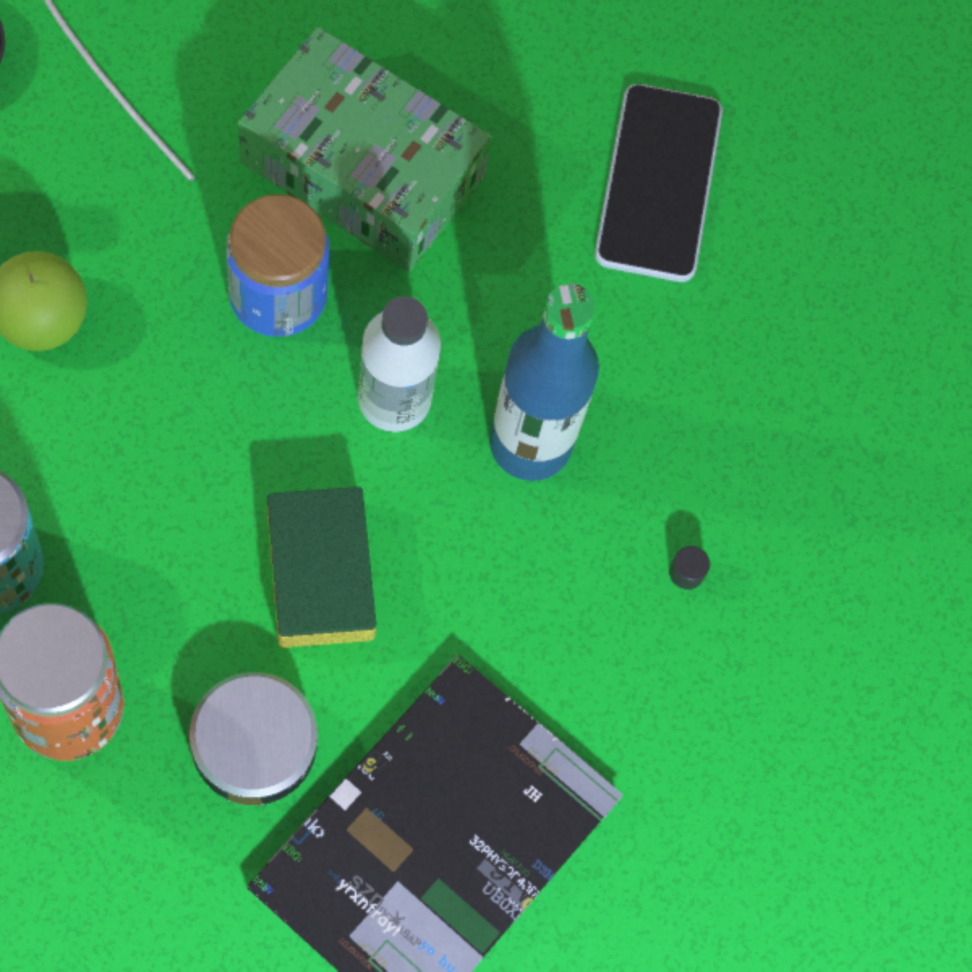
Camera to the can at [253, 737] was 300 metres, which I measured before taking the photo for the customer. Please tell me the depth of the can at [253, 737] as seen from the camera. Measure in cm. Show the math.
300 metres can't be right, so I'll go by the picture.
Actual size ≈ 8.4 cm
Edges: (190, 738), (316, 738)
Size in the image = 316 - 190 = 126 px
Focal length ≈ 2220 px
Depth = focal length * actual size / size in the image = 2220 * 8.4 / 126 = 148.0 cm
